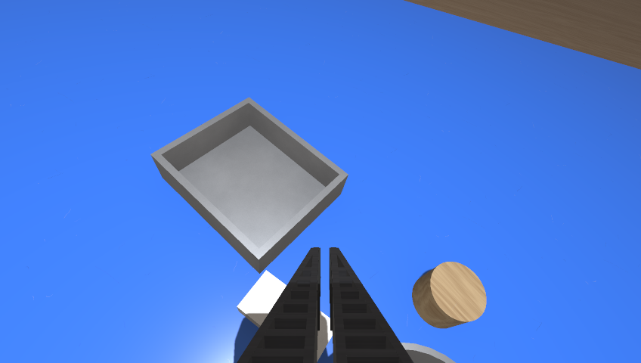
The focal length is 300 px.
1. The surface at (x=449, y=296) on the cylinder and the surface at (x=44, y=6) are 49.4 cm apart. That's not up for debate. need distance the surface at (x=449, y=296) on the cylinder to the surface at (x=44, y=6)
49.4 cm
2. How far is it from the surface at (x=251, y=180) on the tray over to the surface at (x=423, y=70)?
26.3 cm
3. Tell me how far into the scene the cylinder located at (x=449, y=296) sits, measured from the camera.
The camera is 19.6 cm from the cylinder located at (x=449, y=296).
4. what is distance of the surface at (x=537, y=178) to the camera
That's 30.7 cm.
